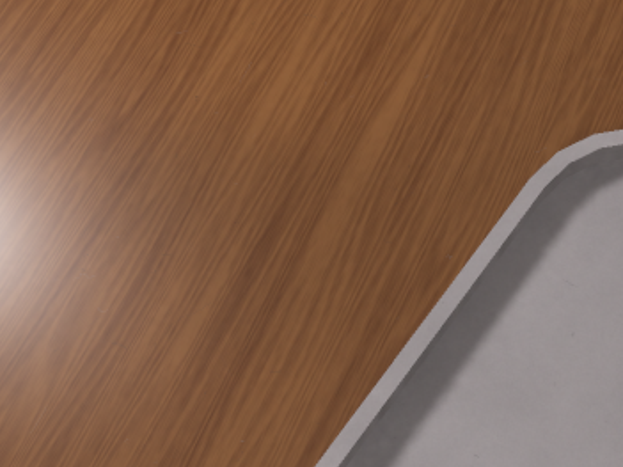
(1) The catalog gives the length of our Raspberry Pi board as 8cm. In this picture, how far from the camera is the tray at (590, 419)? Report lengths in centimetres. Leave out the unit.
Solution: 31
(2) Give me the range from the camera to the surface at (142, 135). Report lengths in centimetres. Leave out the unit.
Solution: 38
